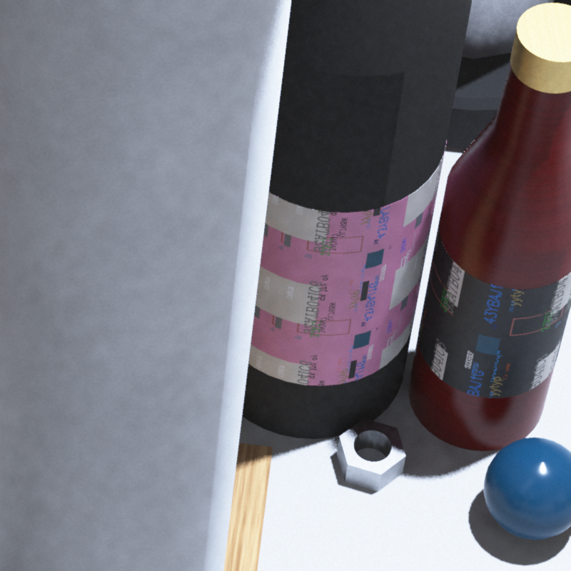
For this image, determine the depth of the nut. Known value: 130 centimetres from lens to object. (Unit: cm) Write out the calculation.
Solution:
Distance from the camera ≈ 130.0 cm (as stated)
So the depth is 130.0 cm.
